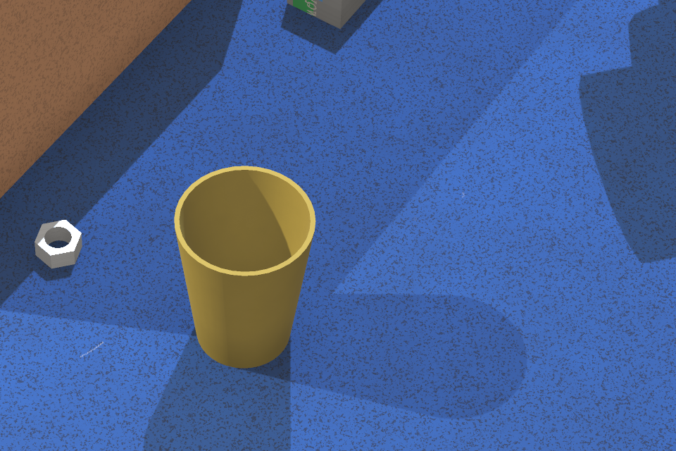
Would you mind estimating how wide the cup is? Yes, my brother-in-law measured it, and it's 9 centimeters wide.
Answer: 9 centimeters
